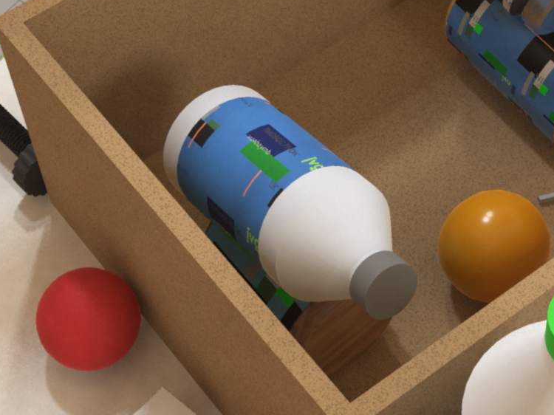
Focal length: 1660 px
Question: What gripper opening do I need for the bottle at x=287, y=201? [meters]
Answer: For the bottle at x=287, y=201, the width is 0.065 m.

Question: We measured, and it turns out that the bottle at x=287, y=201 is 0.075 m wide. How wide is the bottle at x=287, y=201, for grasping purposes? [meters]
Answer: Edge to edge, the bottle at x=287, y=201 spans 0.075 m.

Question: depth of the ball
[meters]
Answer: The ball has a depth from the camera of 1.017 m.

